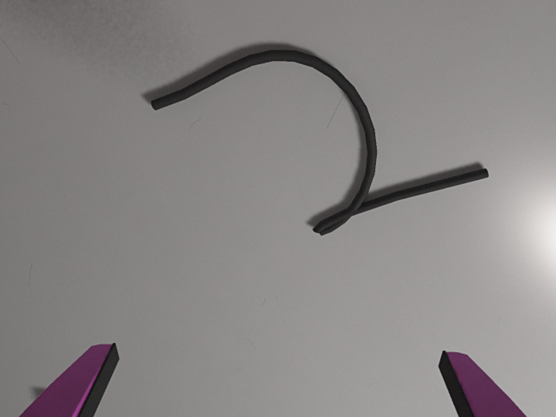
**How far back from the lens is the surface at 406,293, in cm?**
25.5

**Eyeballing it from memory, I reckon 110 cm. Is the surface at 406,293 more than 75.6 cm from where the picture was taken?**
No

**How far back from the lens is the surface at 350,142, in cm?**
21

